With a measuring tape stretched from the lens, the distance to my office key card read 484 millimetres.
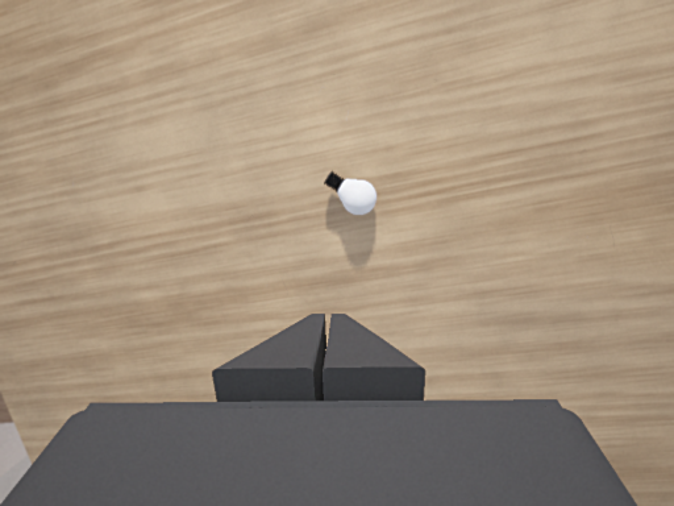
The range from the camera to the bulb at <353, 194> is 351 millimetres.
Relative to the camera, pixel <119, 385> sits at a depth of 486 millimetres.
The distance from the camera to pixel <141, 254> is 437 millimetres.
